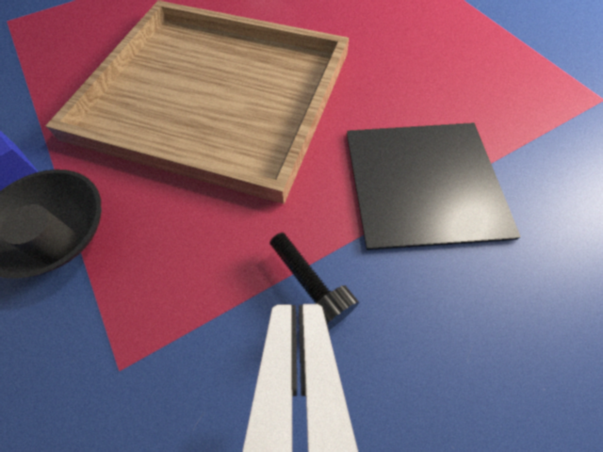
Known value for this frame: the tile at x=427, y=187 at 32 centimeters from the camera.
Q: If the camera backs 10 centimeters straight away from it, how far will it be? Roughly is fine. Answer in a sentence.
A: That would be 42 centimeters.
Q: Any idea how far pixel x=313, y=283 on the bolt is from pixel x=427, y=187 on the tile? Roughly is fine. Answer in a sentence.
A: Measured point to point, pixel x=313, y=283 on the bolt and pixel x=427, y=187 on the tile are 14 centimeters apart.
